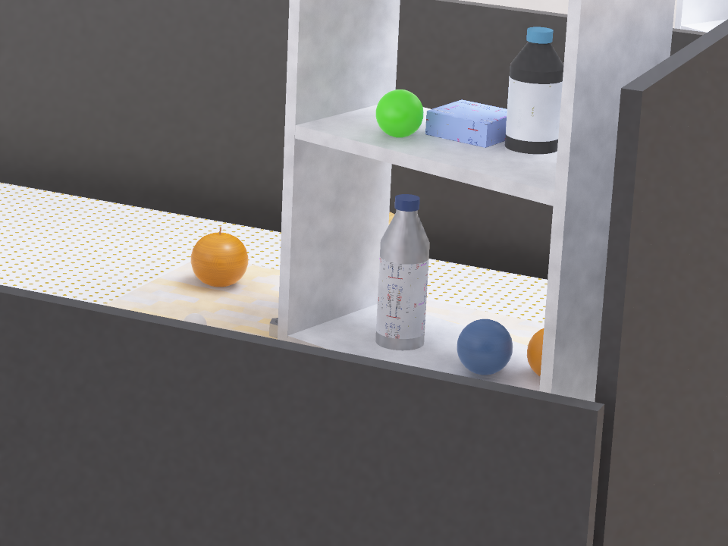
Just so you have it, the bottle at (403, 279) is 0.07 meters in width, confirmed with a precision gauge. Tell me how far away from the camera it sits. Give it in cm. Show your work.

Physical size = 7.0 cm (given)
Edges: (379, 271), (428, 273)
Apparent size = √((428 − 379)² + (273 − 271)²) = 49 px
Focal length ≈ 2230 px
Depth = focal length × physical size ÷ apparent size = 2230 × 7.0 ÷ 49 = 318.6 cm
